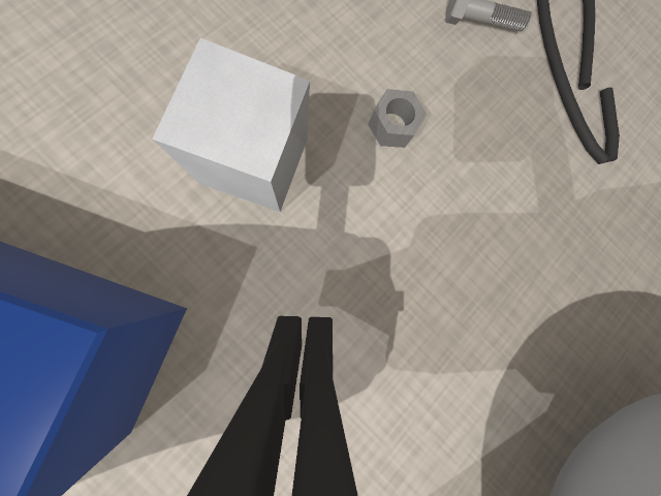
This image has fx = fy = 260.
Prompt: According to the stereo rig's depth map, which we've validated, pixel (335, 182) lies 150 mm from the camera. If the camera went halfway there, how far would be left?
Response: That would be 75 mm.

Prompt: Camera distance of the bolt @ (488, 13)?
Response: 163 mm from the camera.

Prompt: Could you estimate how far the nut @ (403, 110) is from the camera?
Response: That's 153 mm.

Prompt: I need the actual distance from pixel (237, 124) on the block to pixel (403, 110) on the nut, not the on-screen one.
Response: 101 mm

